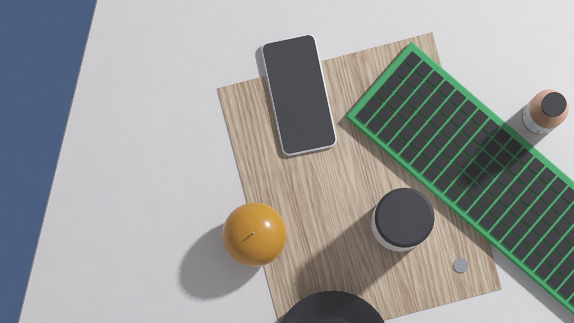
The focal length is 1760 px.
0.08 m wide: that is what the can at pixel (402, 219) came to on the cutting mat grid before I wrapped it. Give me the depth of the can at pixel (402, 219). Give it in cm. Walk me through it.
Physical size = 8.0 cm (given)
Edge pixels: (379, 242), (425, 196)
Size in pixels = √((425 − 379)² + (242 − 196)²) = 65 px
Depth = focal length × physical size / size in pixels = 1760 × 8.0 / 65 = 216.6 cm
